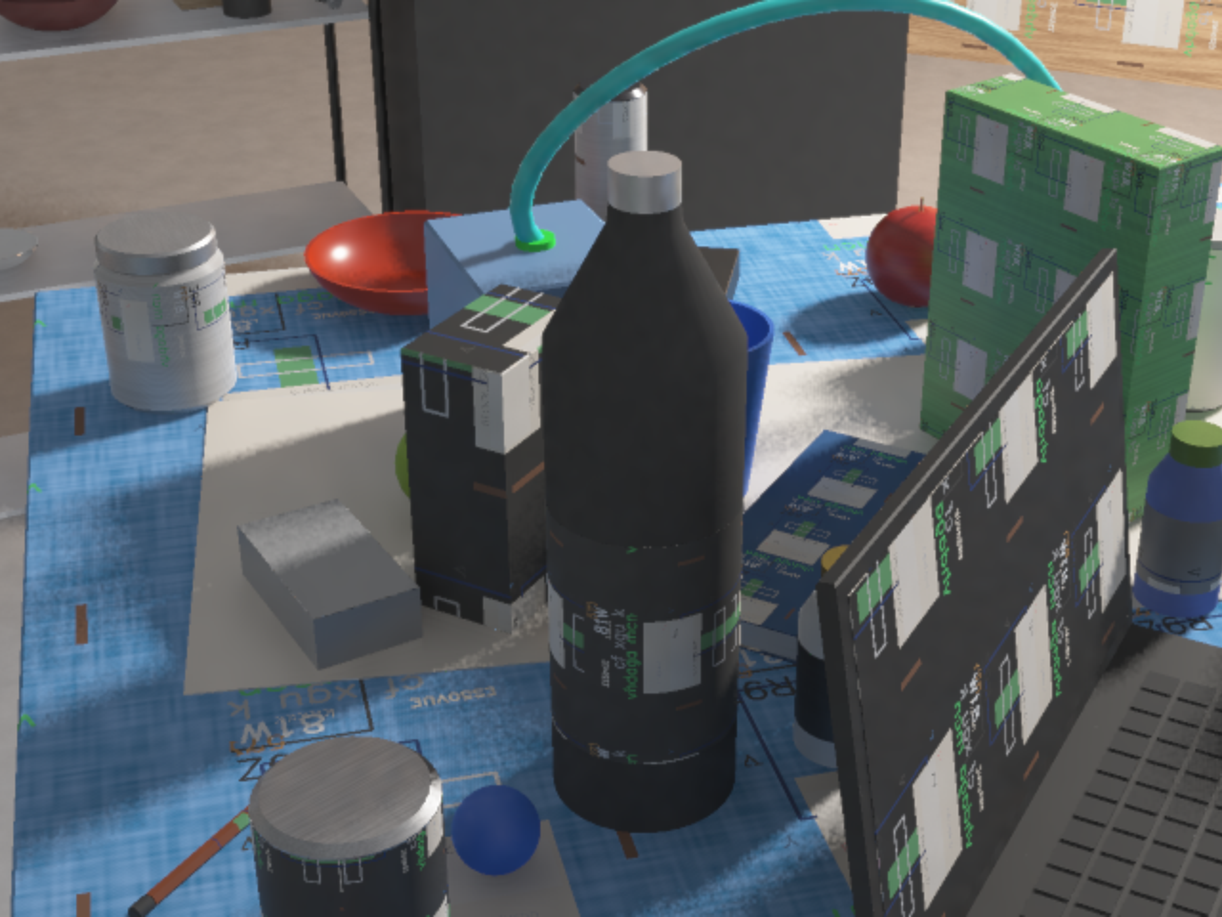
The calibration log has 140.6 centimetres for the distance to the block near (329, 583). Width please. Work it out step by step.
Depth = 140.6 cm (from the question)
Endpoints: (281, 620), (378, 543)
Span in the image = sqrt((378 - 281)**2 + (620 - 543)**2) = 124 px
Focal length ~ 1960 px
Physical span = depth * span in the image / focal length = 140.6 * 124 / 1960 = 8.9 cm
